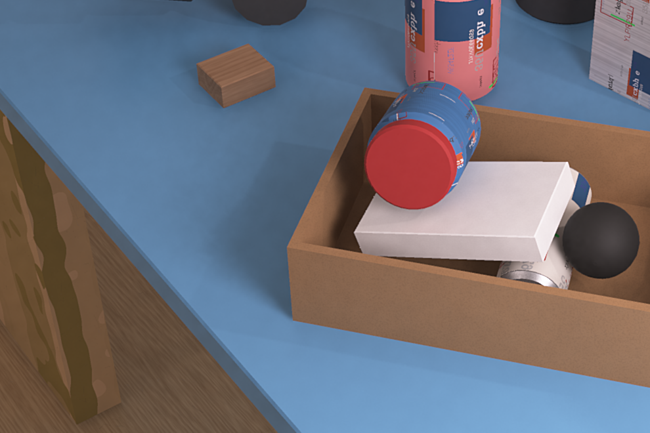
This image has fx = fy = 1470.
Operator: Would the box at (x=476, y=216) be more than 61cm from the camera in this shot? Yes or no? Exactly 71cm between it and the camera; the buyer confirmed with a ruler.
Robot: Yes.
